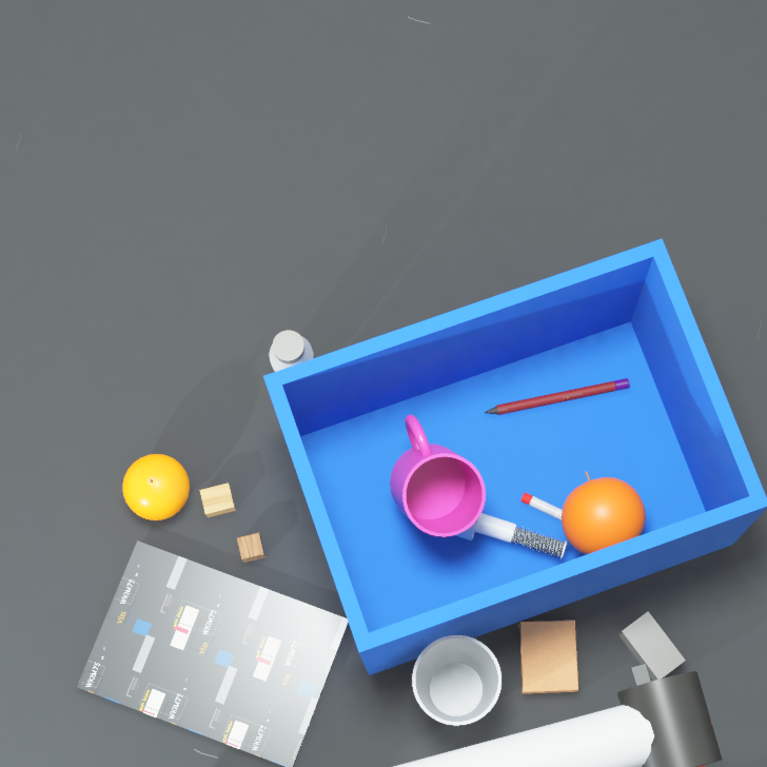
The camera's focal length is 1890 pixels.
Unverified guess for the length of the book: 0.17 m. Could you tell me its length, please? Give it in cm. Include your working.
Distance ≈ 183.2 cm
Edge pixels: (108, 613), (320, 694)
Size in the image = sqrt((320 - 108)^2 + (694 - 613)^2) = 227 px
Physical size = distance * size in the image / focal length = 183.2 * 227 / 1890 = 22.0 cm
